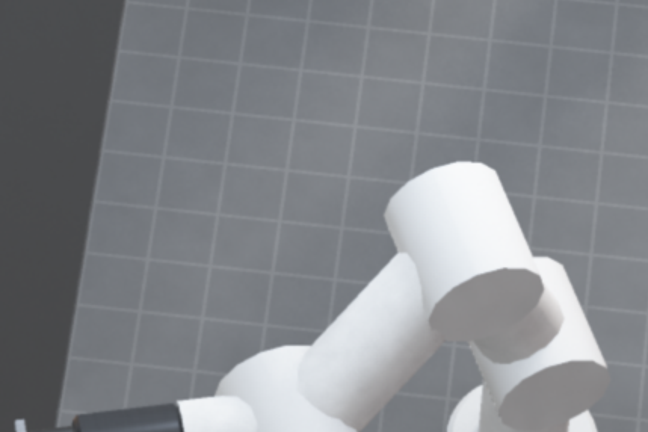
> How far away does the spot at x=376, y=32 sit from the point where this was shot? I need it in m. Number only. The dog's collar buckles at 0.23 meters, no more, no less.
4
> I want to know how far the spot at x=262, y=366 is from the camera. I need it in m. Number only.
3.6
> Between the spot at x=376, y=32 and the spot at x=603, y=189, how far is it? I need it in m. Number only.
0.2
